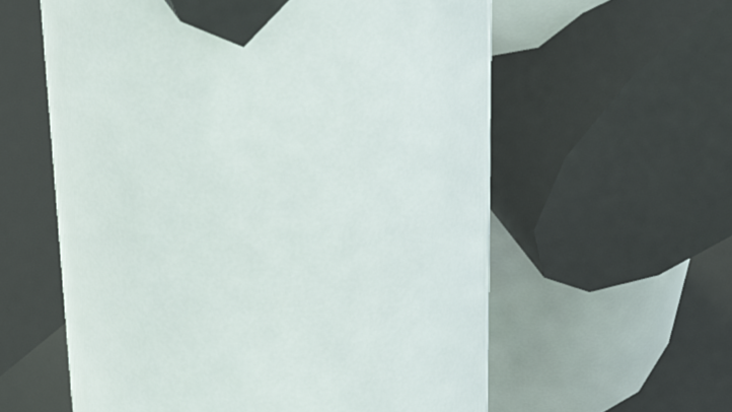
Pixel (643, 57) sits 48.1 centimeters from the camera.
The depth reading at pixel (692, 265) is 69.3 centimeters.
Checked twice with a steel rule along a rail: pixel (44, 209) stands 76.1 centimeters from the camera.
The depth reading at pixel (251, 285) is 42.5 centimeters.
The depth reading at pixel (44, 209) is 76.1 centimeters.
